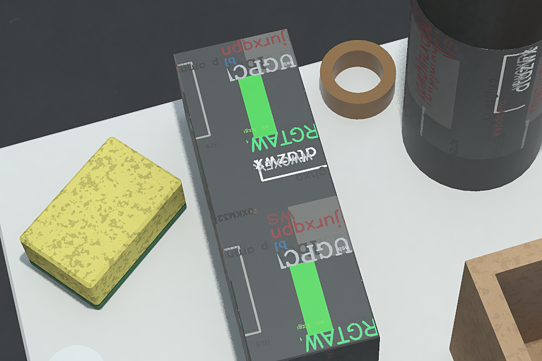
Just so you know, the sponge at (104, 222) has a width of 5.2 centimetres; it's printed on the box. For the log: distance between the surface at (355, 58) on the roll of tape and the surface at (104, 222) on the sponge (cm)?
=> Straight line: 16.2 centimetres.
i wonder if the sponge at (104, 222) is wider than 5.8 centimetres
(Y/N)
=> N
